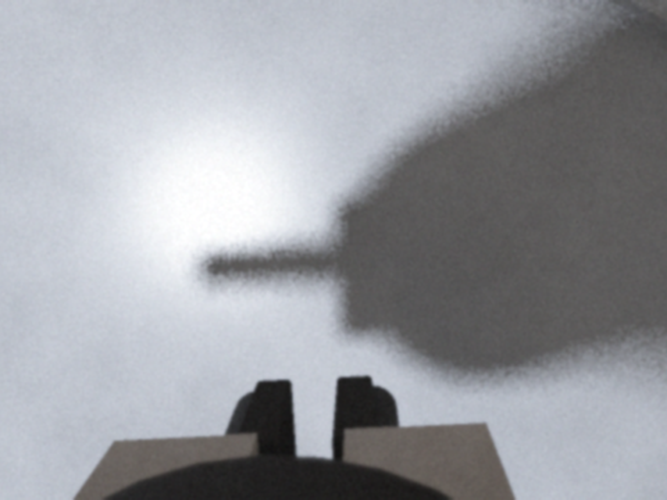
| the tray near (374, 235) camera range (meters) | 0.23 |
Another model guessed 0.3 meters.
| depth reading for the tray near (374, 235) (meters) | 0.23 |
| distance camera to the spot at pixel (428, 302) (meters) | 0.23 |
